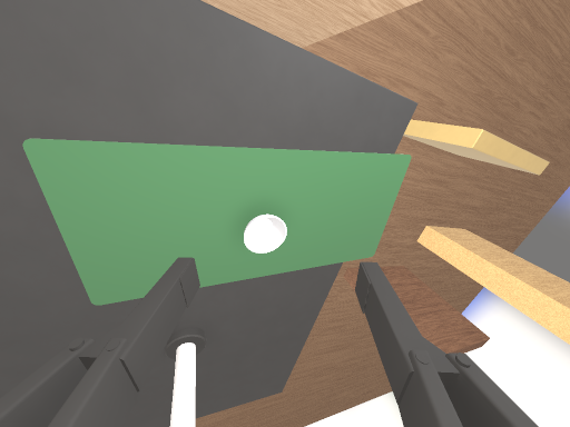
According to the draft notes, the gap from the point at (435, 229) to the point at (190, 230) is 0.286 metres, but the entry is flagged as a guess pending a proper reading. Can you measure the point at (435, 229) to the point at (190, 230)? It's about 2.363 metres.
